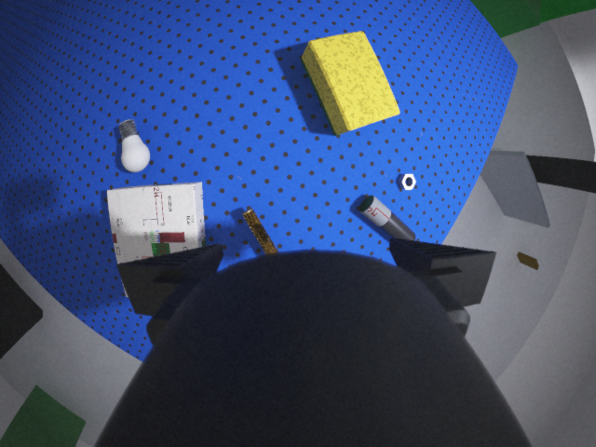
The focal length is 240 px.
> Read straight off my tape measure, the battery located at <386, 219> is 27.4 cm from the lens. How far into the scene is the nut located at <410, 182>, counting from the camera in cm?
29.2 cm.
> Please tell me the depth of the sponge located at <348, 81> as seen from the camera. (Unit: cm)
20.7 cm.
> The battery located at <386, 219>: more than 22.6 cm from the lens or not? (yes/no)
Yes.
